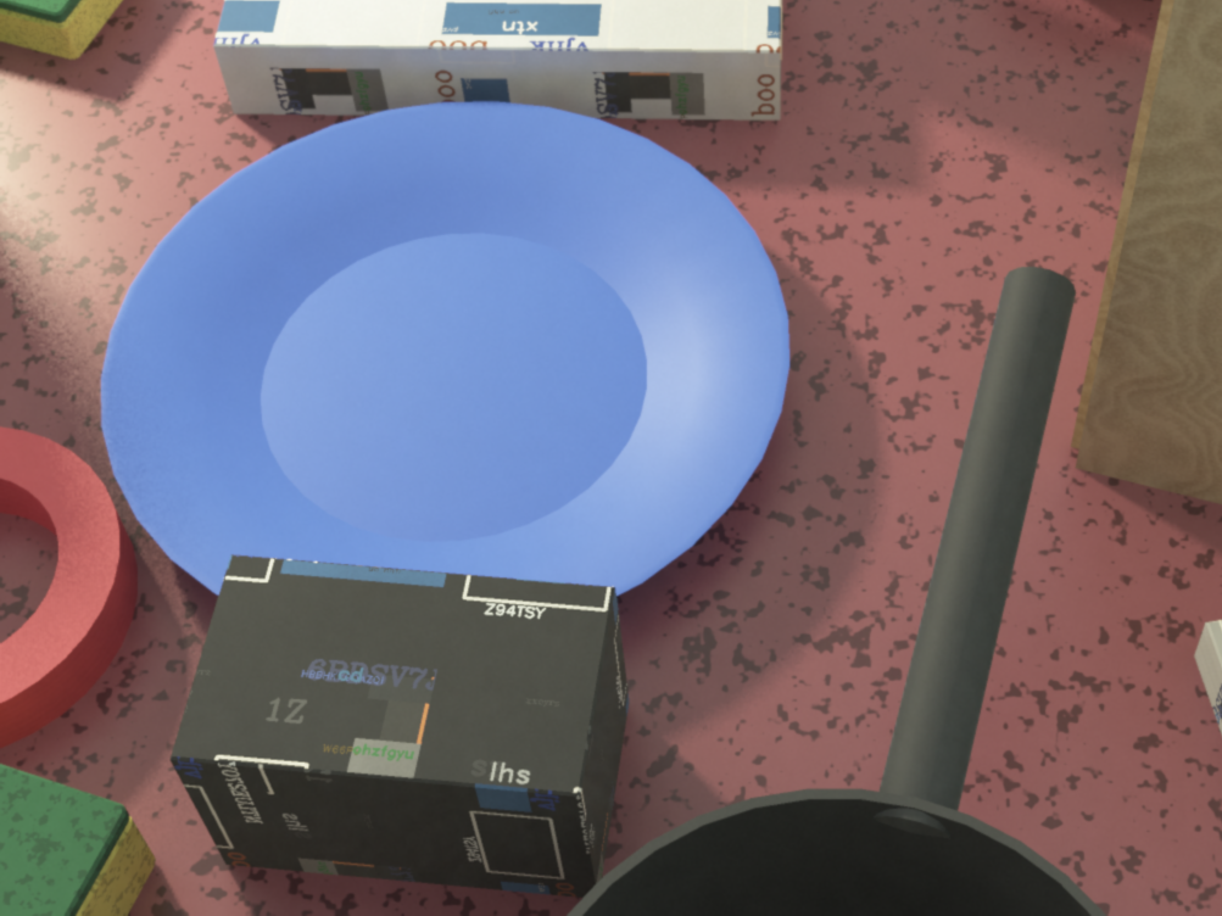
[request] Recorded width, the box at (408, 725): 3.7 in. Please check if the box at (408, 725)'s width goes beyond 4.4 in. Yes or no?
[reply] No
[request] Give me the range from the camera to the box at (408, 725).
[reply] Depth: 16.5 in.
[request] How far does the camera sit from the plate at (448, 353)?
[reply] 21.2 in from the camera.
